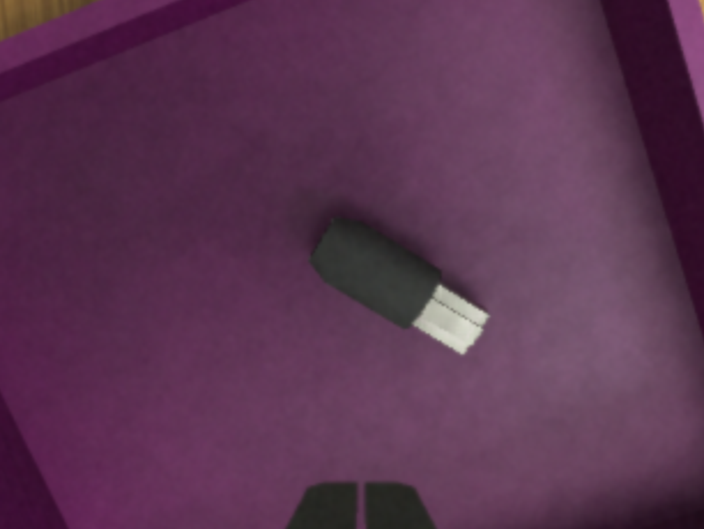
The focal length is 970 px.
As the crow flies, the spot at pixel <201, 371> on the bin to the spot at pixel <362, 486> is 2.1 inches.
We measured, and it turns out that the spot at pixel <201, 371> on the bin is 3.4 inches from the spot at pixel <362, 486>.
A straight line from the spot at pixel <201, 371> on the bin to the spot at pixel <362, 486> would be 3.4 inches long.
